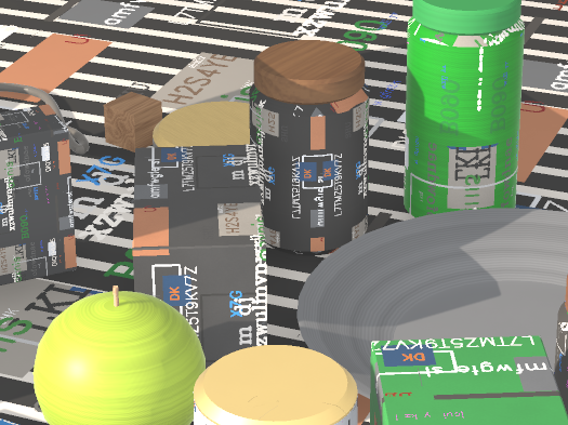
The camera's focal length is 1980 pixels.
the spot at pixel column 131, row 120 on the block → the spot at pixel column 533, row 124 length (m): 0.265
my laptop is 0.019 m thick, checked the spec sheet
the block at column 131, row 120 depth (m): 1.266
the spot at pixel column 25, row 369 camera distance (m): 1.038
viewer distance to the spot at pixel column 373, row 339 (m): 1.05
